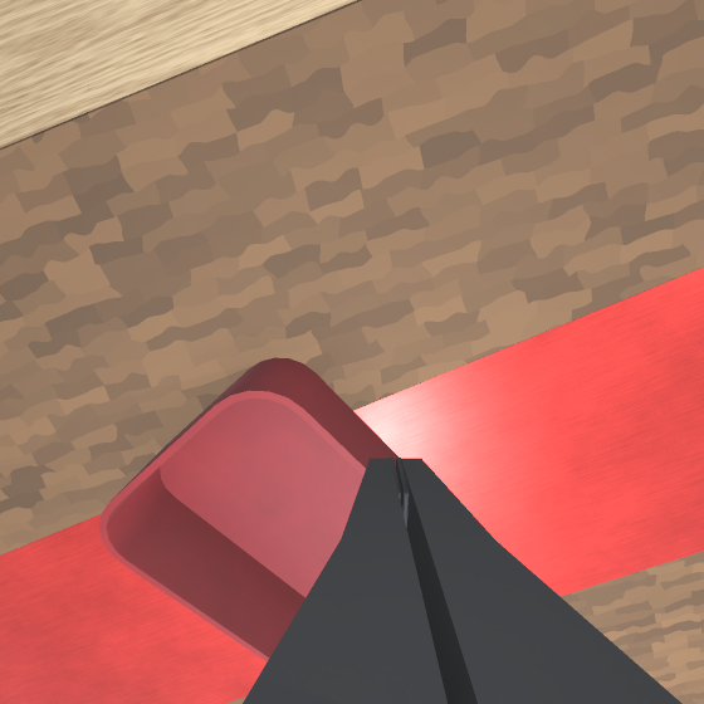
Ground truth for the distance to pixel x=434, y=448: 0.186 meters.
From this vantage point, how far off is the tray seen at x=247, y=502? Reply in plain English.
That's 0.191 meters.

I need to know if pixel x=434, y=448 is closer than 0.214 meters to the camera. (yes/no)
Yes.

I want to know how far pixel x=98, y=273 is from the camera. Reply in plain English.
The camera is 0.155 meters from pixel x=98, y=273.

